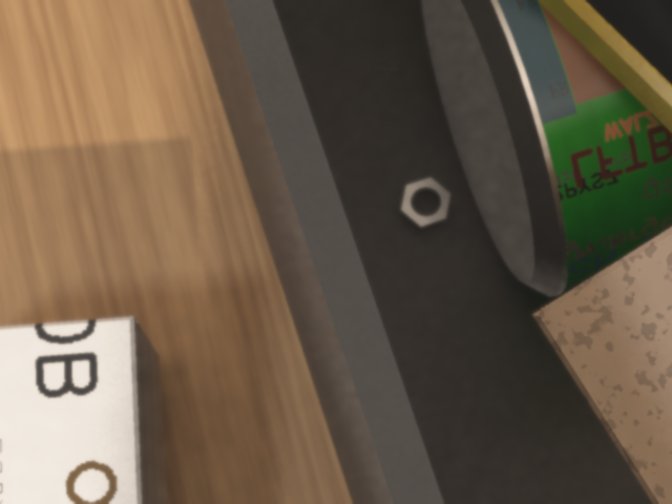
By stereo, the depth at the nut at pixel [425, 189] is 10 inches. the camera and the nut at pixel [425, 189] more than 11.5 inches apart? no
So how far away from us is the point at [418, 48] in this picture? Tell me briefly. It's 10.3 inches away.
